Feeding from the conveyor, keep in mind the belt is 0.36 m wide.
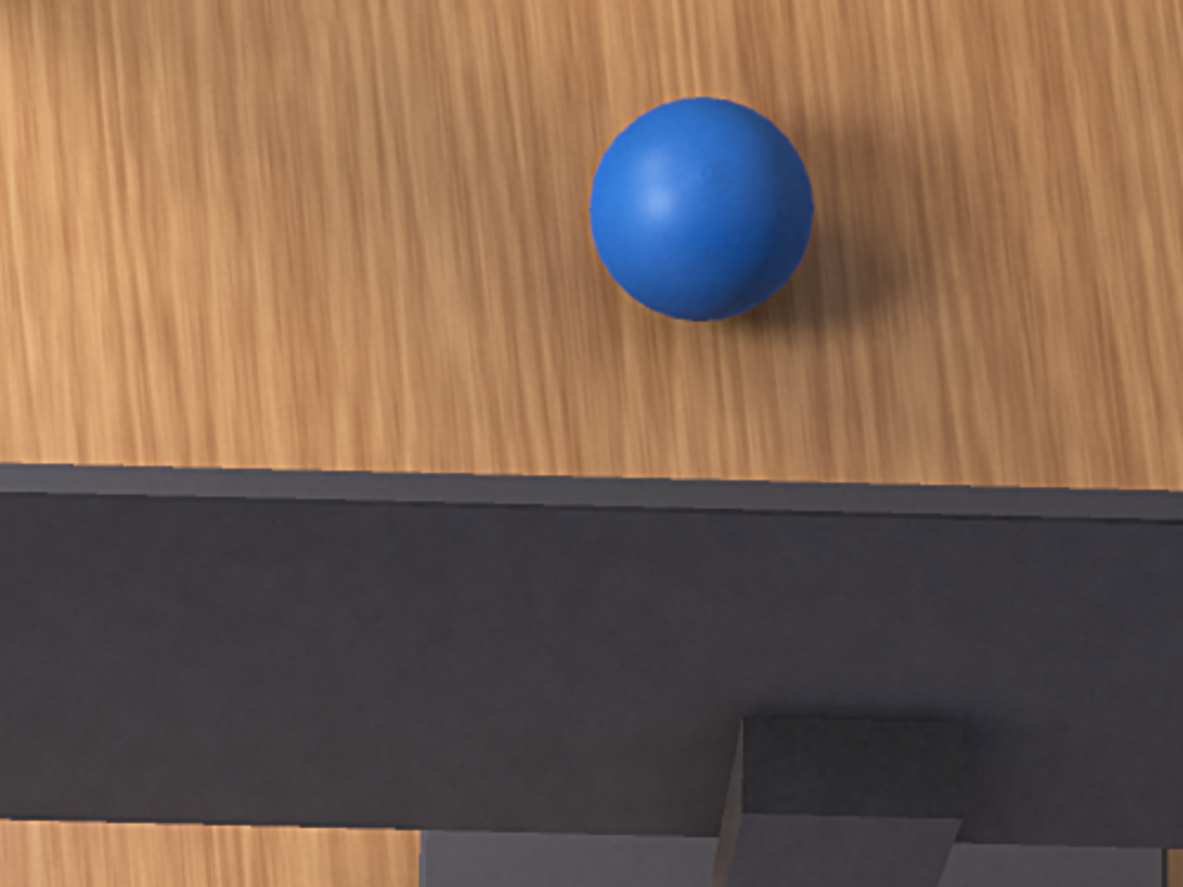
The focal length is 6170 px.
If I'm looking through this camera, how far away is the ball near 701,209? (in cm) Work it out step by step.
True size: about 6.6 cm
Opposite edges: (623, 287), (780, 130)
Size in the image = sqrt((780 - 623)^2 + (287 - 130)^2) = 222 px
Distance = focal length * true size / size in the image = 6170 * 6.6 / 222 = 183.4 cm
